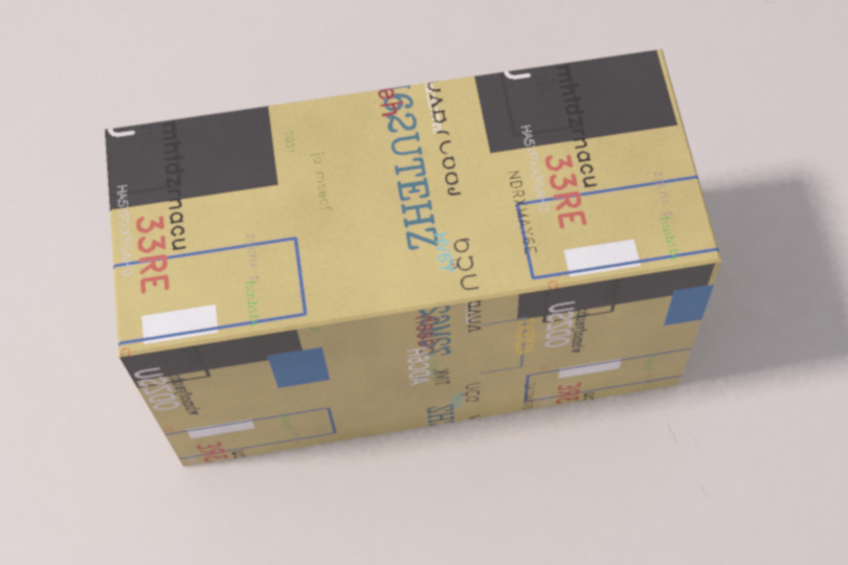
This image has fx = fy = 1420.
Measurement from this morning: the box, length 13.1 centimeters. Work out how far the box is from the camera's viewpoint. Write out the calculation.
Real size = 13.1 cm, as given
Endpoints: (115, 302), (708, 216)
Size in the image = √((708 − 115)² + (302 − 216)²) = 599 px
Depth = focal length × real size ÷ size in the image = 1420 × 13.1 ÷ 599 = 31.1 cm
